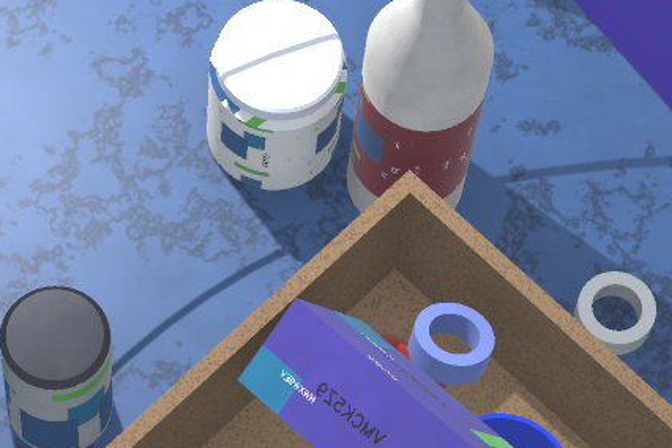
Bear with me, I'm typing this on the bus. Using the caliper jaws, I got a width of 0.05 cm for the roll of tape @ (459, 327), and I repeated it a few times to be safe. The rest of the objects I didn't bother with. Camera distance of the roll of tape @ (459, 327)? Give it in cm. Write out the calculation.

0.05 cm can't be right, so I'll go by the picture.
Real span ≈ 4.9 cm
Opposite edges: (412, 330), (490, 356)
Span in pixels = √((490 − 412)² + (356 − 330)²) = 82 px
Focal length ≈ 2960 px
Distance from the camera = focal length × real span / span in pixels = 2960 × 4.9 / 82 = 176.9 cm
